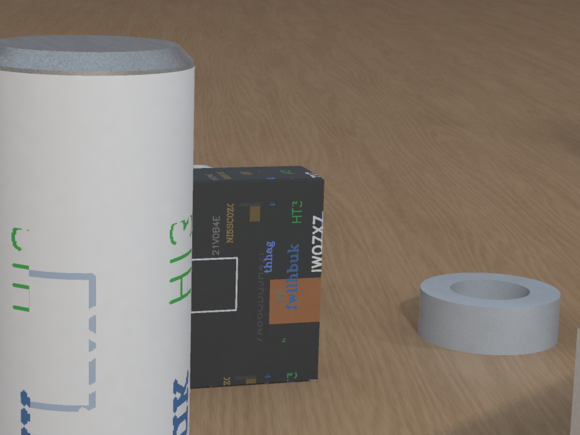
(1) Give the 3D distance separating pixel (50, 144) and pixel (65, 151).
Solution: Around 0.004 m
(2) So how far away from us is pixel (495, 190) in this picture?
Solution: Around 0.918 m
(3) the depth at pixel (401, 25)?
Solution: Around 2.219 m
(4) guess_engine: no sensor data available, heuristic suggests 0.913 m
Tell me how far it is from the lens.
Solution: Around 2.219 m
